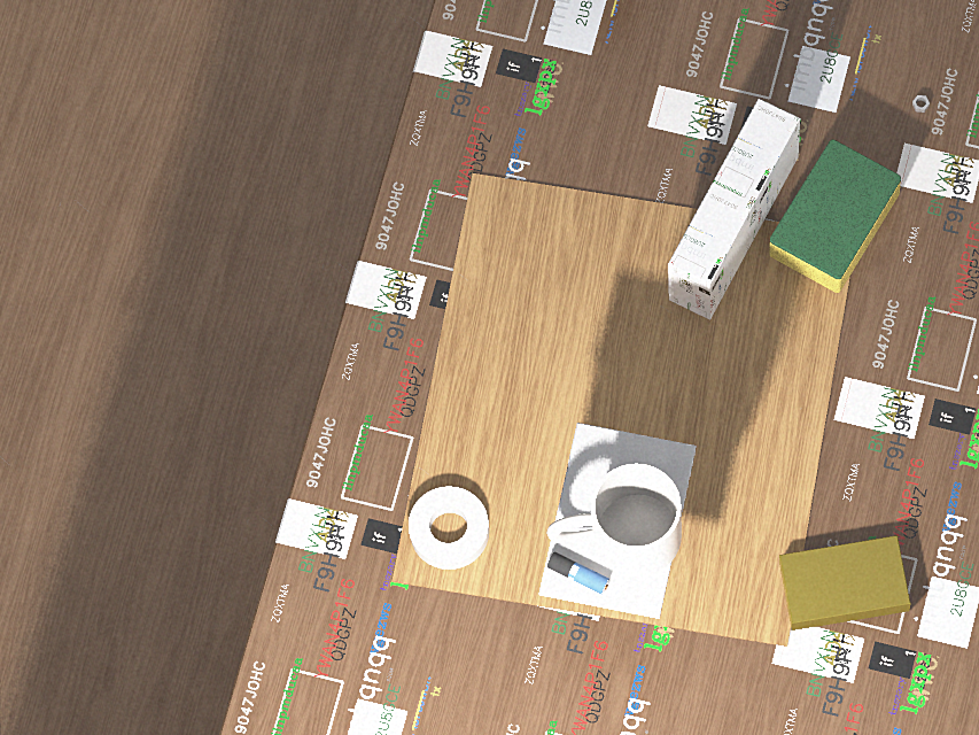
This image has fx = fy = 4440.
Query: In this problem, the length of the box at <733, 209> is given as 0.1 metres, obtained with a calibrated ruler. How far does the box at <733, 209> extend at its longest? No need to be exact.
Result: 0.1 metres
